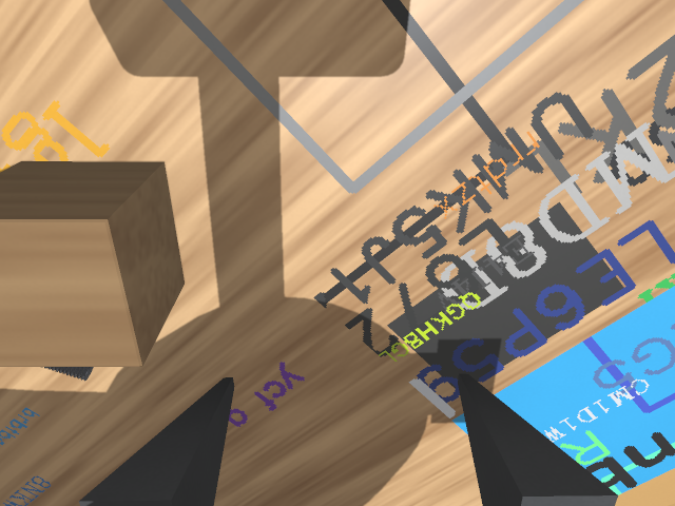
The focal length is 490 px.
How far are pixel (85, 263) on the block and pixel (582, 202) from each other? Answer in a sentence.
It comes to 4.3 inches.
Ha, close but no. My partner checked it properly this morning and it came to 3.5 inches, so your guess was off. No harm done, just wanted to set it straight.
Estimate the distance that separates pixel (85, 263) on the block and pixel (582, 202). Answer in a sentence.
It comes to 3.5 inches.
